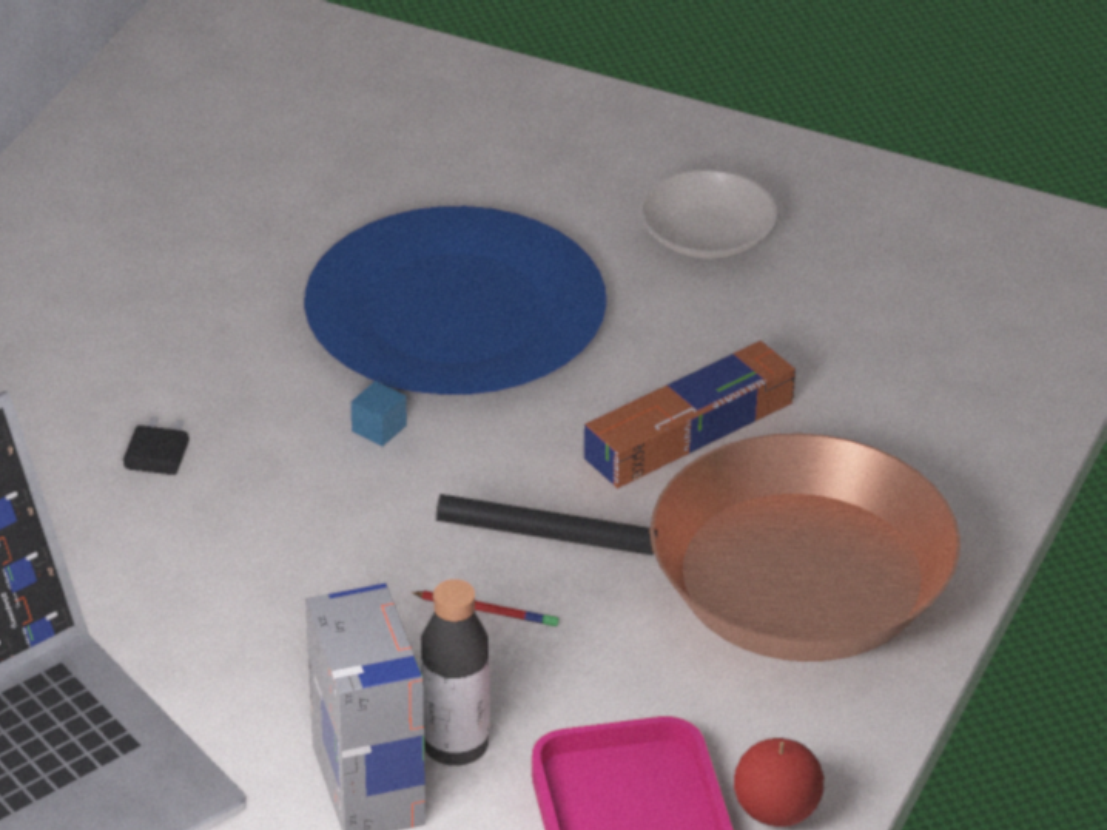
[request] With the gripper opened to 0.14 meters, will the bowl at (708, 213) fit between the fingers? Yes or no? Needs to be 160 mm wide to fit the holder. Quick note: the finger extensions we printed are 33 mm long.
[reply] Yes
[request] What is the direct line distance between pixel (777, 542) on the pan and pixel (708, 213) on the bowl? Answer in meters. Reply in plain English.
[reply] The Euclidean distance from pixel (777, 542) on the pan to pixel (708, 213) on the bowl measures 0.43 meters.
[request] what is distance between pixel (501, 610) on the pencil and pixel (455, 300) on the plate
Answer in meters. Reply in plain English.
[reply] Straight-line distance, pixel (501, 610) on the pencil to pixel (455, 300) on the plate: 0.39 meters.
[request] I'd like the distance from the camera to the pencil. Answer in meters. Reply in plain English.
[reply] The pencil sits 2.74 meters from the camera.
